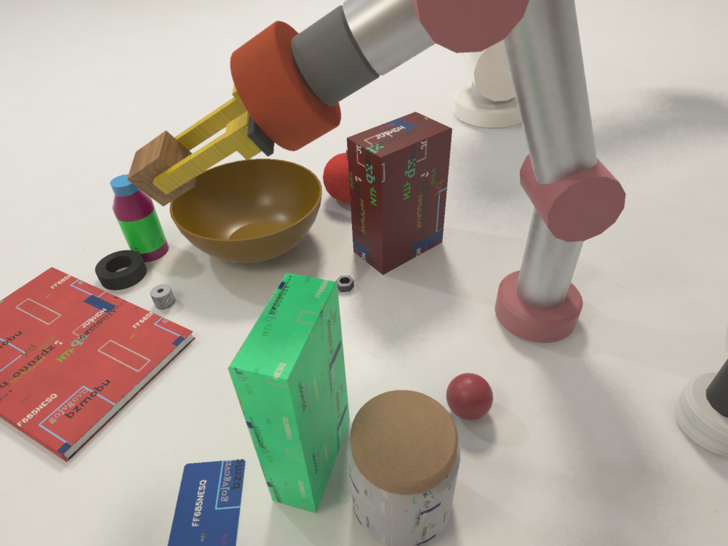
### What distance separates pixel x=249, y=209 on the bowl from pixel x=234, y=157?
about 19.5 centimetres

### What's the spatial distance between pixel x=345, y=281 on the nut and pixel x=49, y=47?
about 130.1 centimetres

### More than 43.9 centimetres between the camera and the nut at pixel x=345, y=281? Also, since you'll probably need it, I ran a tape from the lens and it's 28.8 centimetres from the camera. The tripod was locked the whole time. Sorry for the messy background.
no

